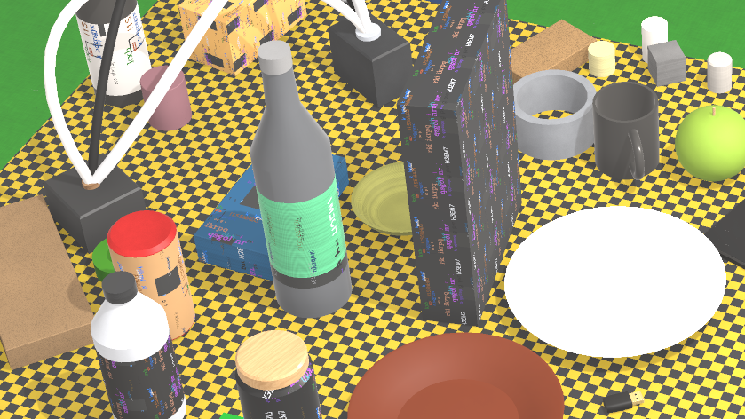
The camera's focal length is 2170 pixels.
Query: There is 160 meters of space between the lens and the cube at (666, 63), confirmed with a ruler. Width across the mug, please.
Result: approximately 0.07 meters
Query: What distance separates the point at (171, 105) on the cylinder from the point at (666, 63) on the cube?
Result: approximately 0.54 meters
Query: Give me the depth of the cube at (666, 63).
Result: About 2.38 meters, going by the photo. Is 160 meters a typo?
